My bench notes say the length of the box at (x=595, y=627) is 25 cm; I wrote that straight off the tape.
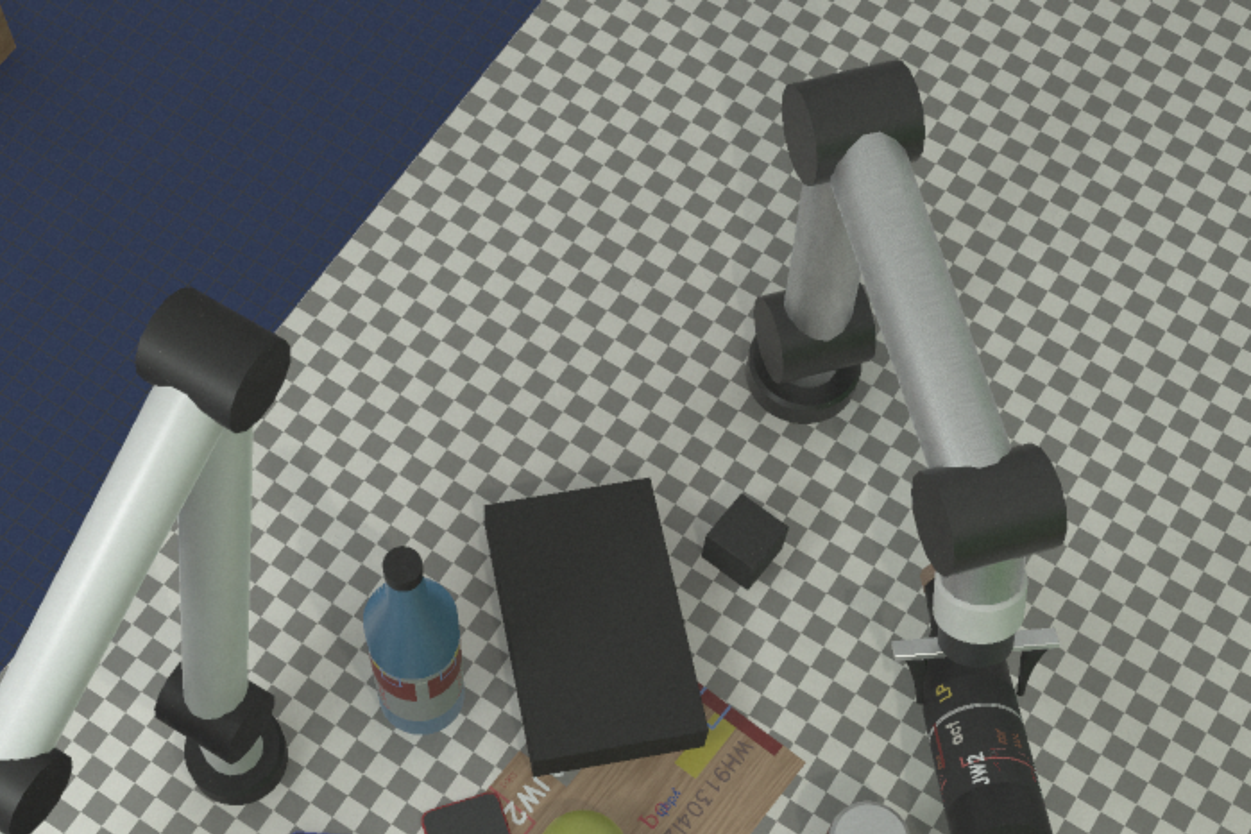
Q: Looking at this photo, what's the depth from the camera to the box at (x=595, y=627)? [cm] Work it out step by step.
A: Physical size ≈ 25.0 cm, as given
Edges: (570, 490), (622, 761)
Size in the image = √((622 − 570)² + (761 − 490)²) = 276 px
Focal length ≈ 1950 px
Distance from the camera = focal length × physical size / size in the image = 1950 × 25.0 / 276 = 176.6 cm
